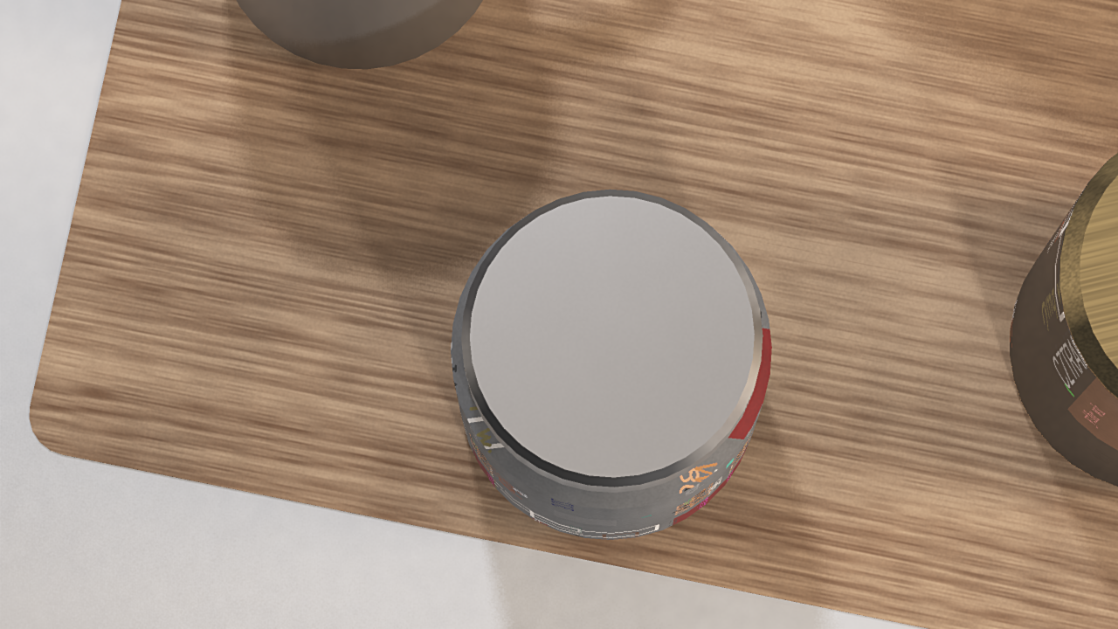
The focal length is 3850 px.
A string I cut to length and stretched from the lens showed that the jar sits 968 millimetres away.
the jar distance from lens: 968 millimetres
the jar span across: 82 millimetres
